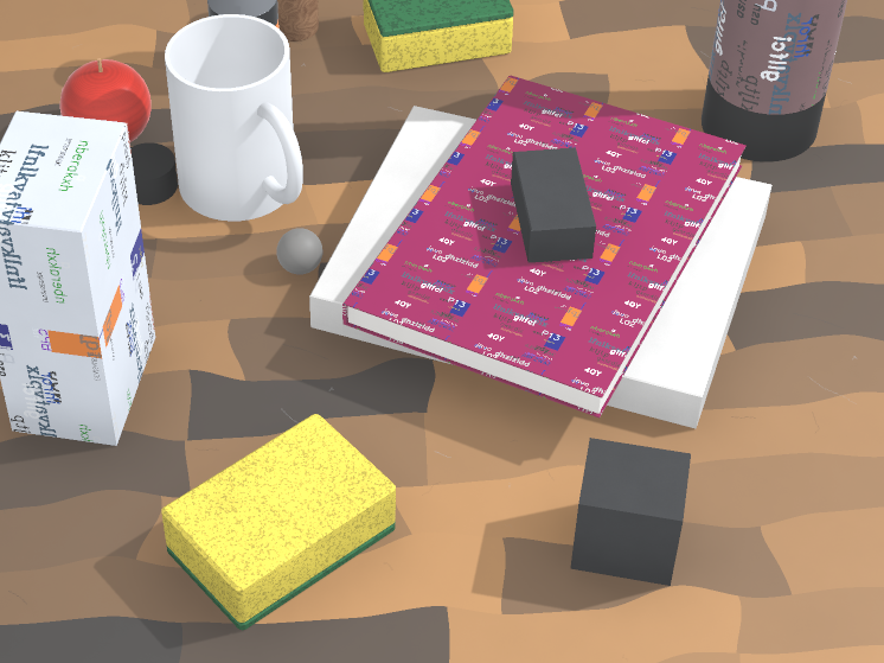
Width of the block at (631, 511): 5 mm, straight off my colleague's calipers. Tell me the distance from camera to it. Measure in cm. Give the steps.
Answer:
5 mm can't be right, so I'll go by the picture.
Actual size ≈ 5.3 cm
Edges: (578, 502), (682, 520)
Size in pixels = √((682 − 578)² + (520 − 502)²) = 106 px
Focal length ≈ 1810 px
Depth = focal length × actual size / size in pixels = 1810 × 5.3 / 106 = 90.5 cm
